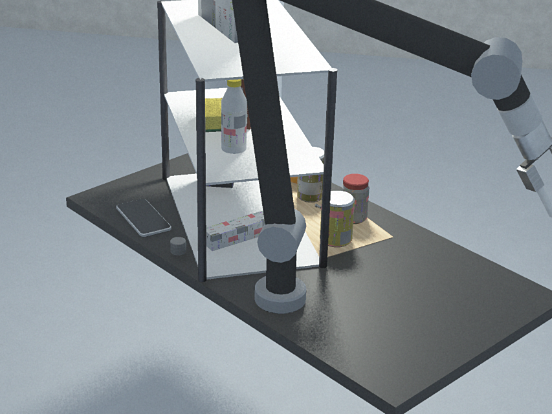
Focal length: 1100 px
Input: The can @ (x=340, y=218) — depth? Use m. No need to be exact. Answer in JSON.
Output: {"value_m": 2.4}
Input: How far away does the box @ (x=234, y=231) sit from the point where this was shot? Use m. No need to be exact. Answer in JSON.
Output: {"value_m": 2.5}
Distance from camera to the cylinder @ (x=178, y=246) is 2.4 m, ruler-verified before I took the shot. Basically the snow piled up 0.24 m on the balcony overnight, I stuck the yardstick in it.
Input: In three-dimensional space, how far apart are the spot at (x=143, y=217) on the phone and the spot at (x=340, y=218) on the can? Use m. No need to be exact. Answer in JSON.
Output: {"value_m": 0.5}
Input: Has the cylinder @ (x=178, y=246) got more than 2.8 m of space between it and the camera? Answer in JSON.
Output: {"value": false}
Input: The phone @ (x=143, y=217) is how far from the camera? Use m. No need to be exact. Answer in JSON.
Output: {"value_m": 2.5}
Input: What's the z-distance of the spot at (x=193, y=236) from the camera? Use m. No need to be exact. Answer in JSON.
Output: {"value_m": 2.5}
